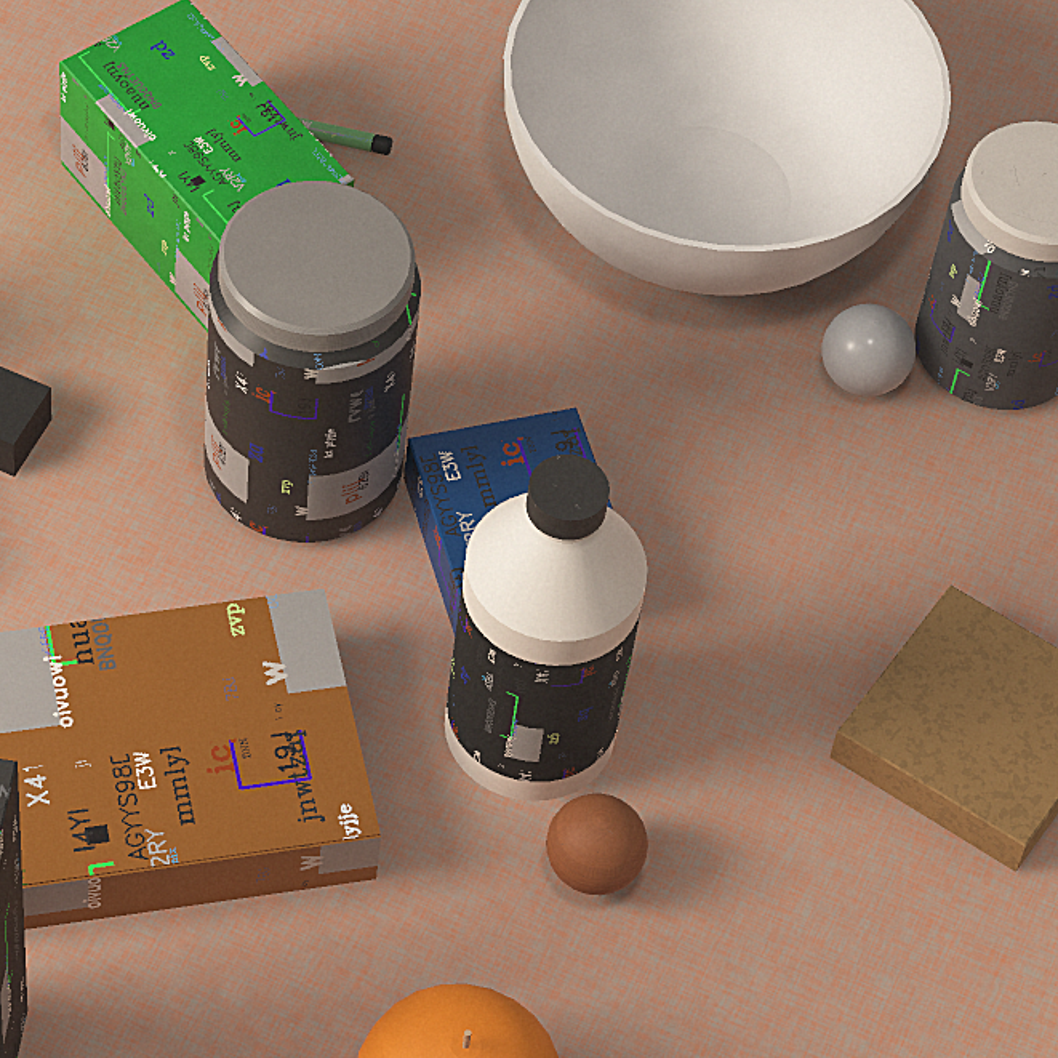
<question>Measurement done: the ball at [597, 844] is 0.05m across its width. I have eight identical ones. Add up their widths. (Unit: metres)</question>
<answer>0.4m</answer>
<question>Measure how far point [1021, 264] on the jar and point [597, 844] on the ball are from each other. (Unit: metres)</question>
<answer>0.39m</answer>
